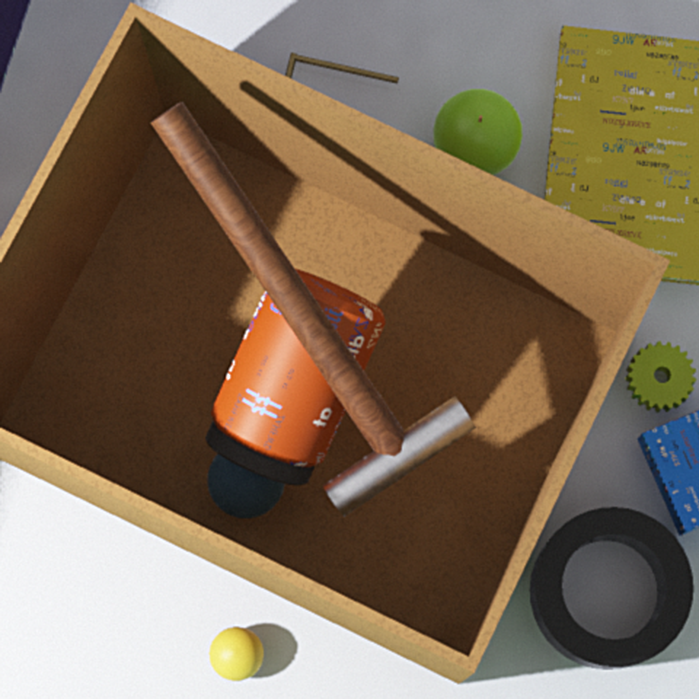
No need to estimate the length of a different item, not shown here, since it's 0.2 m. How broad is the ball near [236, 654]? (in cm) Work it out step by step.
Distance from the camera ≈ 147.8 cm
Opposite edges: (216, 672), (254, 635)
Apparent size = √((254 - 216)² + (672 - 635)²) = 53 px
Focal length ≈ 2050 px
Actual size = distance from the camera × apparent size / focal length = 147.8 × 53 / 2050 = 3.8 cm
